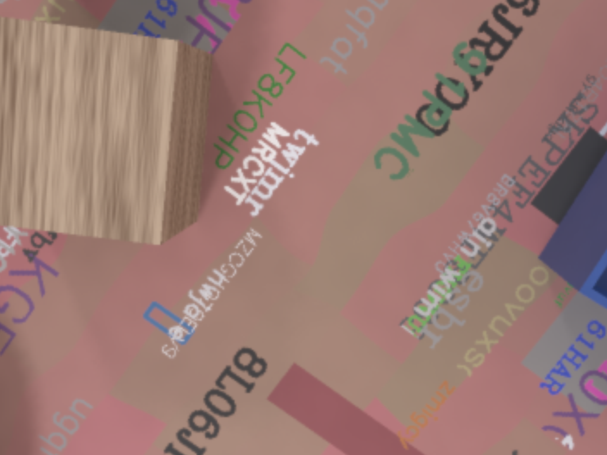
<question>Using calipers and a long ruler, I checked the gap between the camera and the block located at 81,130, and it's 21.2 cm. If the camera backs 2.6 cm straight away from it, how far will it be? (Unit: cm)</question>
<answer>23.8</answer>
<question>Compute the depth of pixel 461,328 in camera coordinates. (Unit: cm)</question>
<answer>26</answer>
